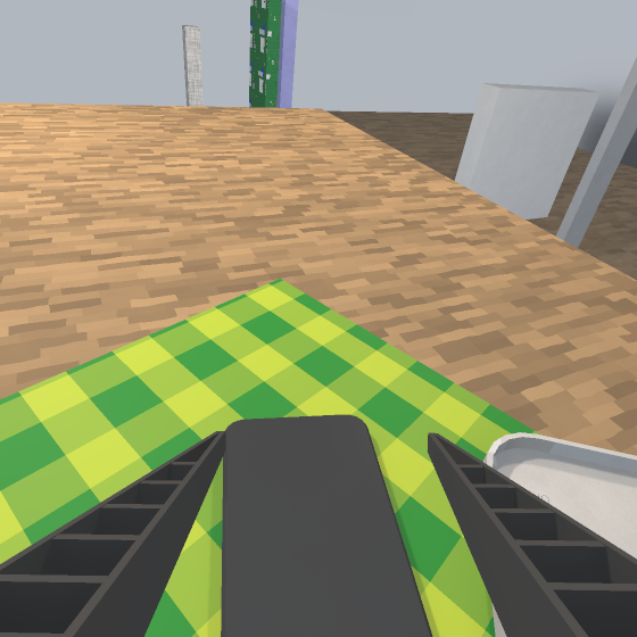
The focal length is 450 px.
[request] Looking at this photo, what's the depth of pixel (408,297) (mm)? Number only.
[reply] 366
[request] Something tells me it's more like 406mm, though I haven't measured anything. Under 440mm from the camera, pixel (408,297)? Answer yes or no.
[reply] Yes
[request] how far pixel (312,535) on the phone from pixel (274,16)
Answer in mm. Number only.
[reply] 1807
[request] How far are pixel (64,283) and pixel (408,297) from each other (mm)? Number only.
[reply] 262
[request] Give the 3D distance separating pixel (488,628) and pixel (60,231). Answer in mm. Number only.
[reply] 414
